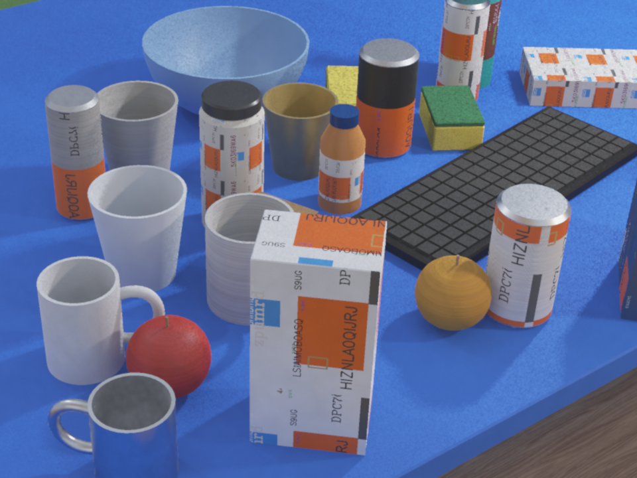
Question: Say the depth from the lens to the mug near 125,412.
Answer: 91.3 centimeters

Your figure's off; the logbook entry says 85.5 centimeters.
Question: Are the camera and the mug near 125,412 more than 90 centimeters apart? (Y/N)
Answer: N

